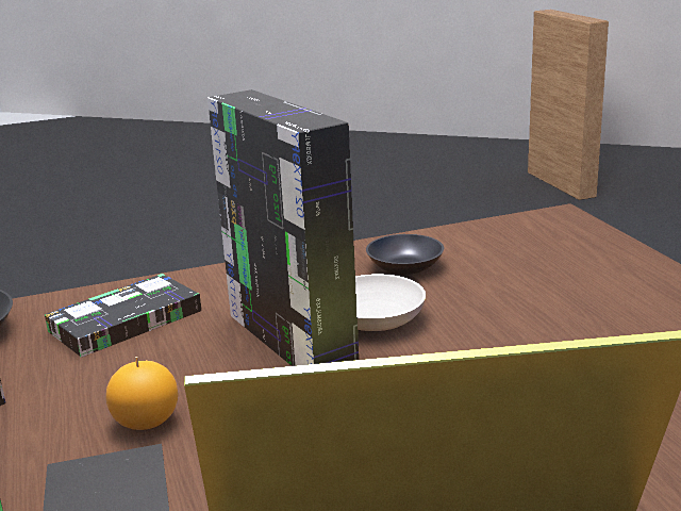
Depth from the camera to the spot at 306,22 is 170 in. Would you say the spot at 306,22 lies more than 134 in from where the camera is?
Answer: yep
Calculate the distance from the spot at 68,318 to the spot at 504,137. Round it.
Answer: 135 in
